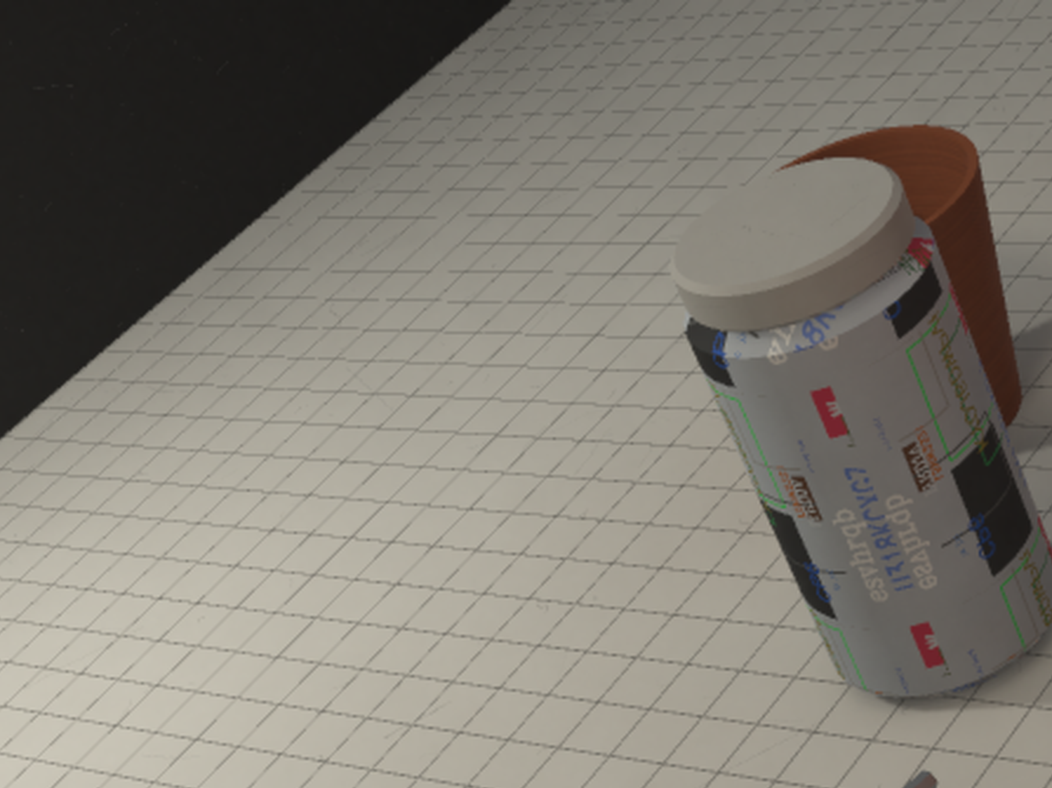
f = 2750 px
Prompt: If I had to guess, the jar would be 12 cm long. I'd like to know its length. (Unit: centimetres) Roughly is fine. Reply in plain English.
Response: It's about 16 cm long.

